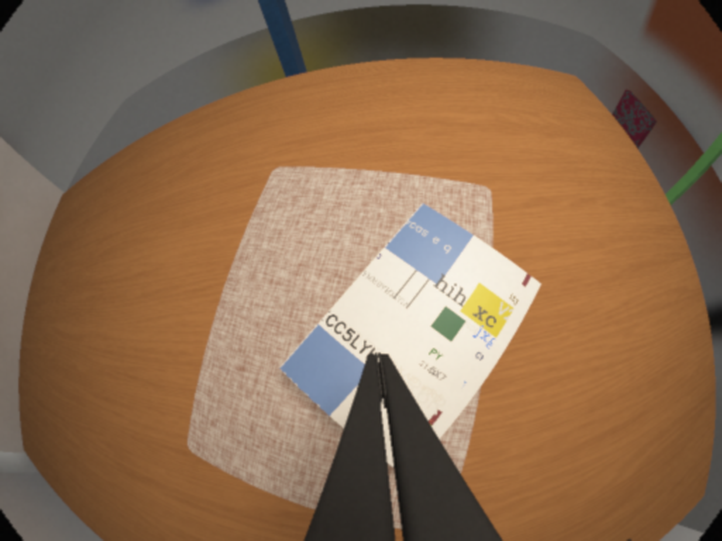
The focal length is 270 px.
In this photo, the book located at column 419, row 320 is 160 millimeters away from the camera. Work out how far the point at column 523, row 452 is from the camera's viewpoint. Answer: 128 millimeters
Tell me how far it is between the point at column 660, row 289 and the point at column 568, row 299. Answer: 137 millimeters
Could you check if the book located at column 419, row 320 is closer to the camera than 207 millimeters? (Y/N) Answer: Y
